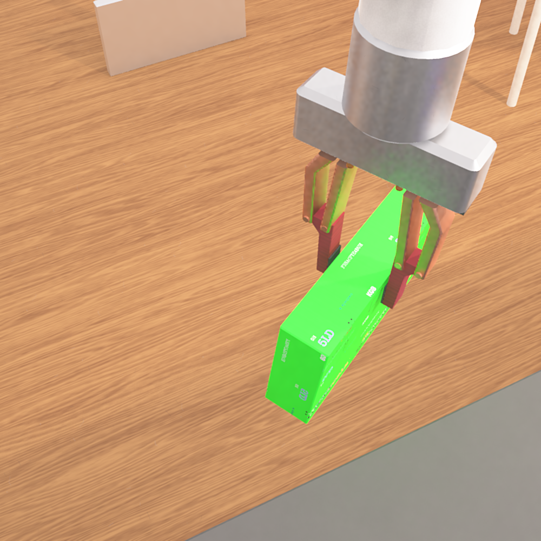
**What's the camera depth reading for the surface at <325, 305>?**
About 51.2 cm.

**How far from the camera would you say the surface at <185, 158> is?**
About 218.2 cm.

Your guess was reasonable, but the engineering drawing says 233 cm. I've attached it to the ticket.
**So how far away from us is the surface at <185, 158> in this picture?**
233 cm.

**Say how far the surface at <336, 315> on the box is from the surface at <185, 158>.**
About 185.1 cm.

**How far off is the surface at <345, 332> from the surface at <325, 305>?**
About 2.6 cm.

